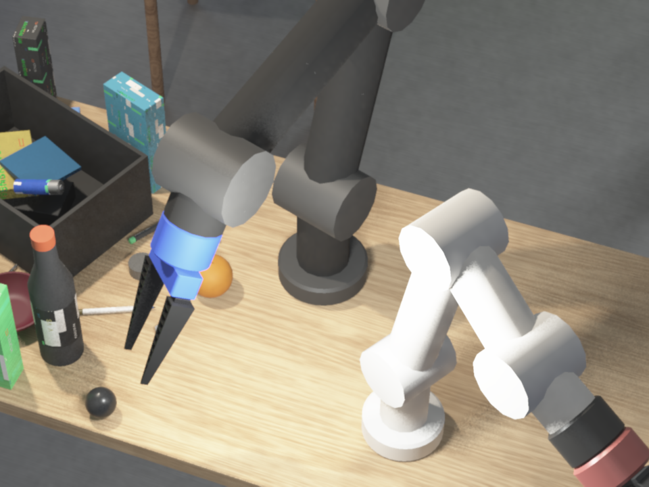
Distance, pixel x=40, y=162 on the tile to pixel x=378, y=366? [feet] 2.1
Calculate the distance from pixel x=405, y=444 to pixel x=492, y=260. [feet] 1.3
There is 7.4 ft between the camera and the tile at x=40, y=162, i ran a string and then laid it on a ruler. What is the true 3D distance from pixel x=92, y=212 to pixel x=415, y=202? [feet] 1.6
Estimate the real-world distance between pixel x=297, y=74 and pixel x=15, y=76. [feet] 2.2
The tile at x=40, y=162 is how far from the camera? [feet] 7.4
